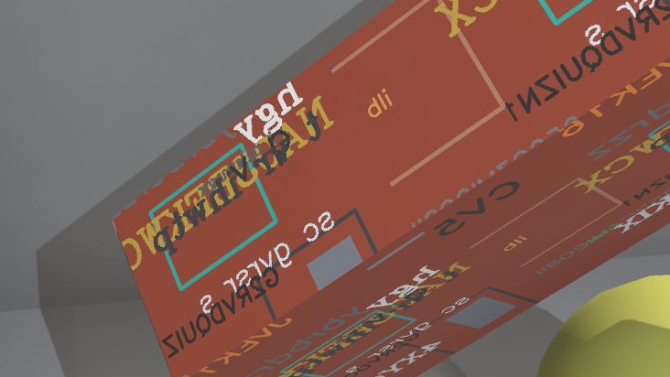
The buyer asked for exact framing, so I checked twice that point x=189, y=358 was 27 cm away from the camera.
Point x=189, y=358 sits 27 cm from the camera.
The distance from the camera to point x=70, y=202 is 41 cm.
